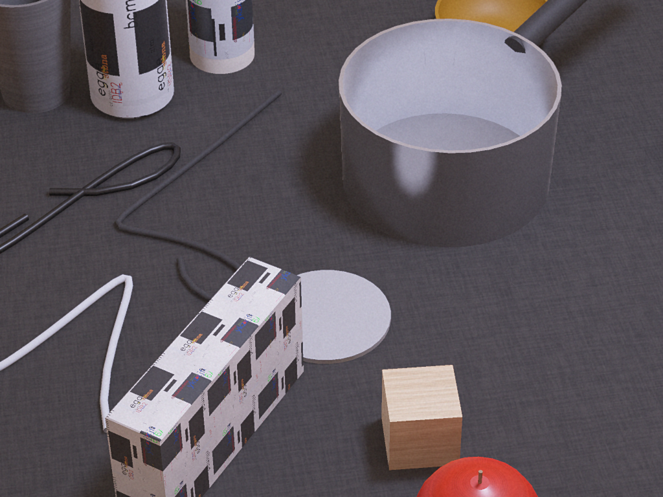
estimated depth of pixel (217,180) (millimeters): 1465
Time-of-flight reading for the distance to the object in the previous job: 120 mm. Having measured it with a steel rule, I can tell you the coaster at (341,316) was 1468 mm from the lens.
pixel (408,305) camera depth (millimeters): 1484
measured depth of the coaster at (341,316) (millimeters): 1468
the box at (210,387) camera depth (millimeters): 1283
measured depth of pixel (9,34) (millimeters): 1607
